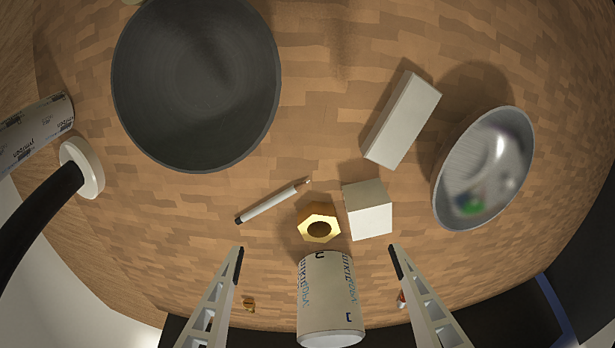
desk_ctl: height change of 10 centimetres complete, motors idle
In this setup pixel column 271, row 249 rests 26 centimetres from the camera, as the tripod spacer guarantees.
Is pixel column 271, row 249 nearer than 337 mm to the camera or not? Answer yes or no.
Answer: yes
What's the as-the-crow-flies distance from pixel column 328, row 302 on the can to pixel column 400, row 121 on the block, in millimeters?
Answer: roughly 182 mm
